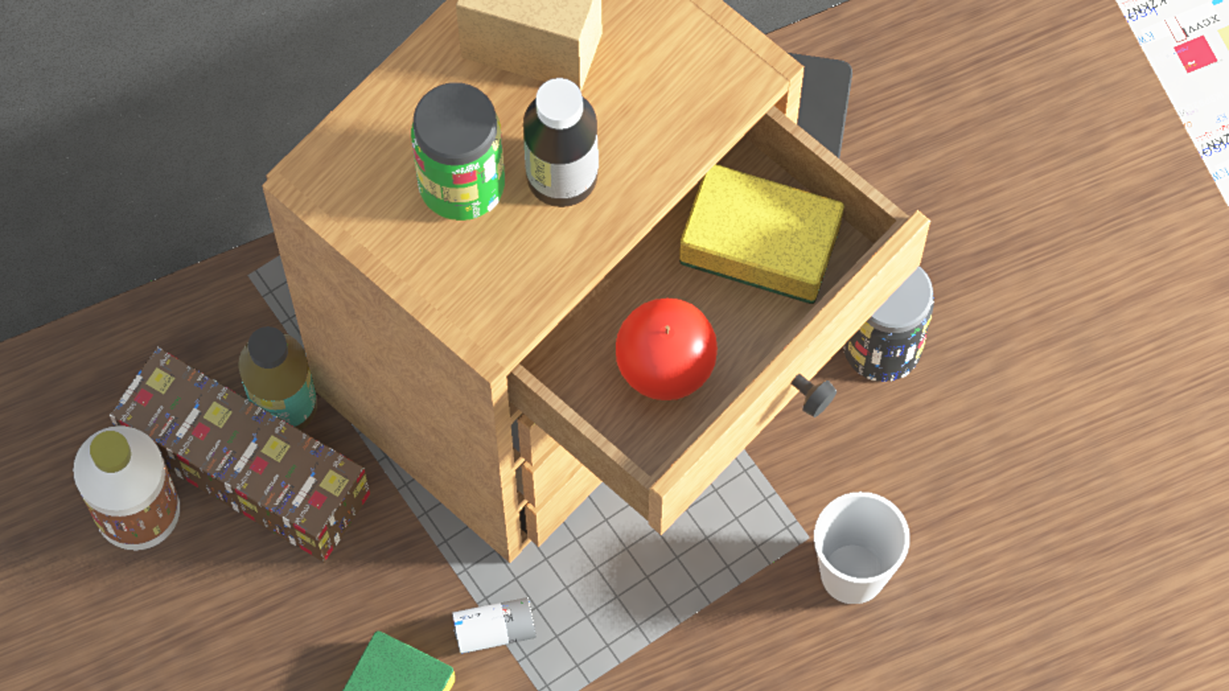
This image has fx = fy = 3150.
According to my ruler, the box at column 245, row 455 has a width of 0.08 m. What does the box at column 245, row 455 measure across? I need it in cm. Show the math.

Physical span: about 8.0 cm (as stated)
No estimate is needed, so the answer is 8.0 cm.
